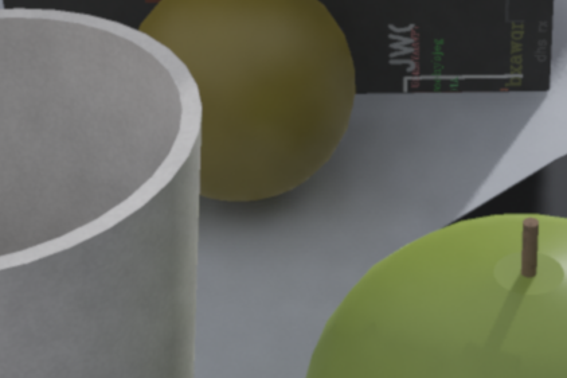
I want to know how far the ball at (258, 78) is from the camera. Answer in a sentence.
The camera sees the ball at (258, 78) at a depth of 36.4 centimeters.
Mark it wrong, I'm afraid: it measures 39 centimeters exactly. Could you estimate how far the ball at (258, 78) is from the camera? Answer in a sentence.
Relative to the camera, the ball at (258, 78) sits at a depth of 39 centimeters.
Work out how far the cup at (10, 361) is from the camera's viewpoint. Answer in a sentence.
The camera depth at the cup at (10, 361) is 24.5 centimeters.
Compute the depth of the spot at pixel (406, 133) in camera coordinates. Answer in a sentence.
The camera is separated from the spot at pixel (406, 133) by 45.2 centimeters.
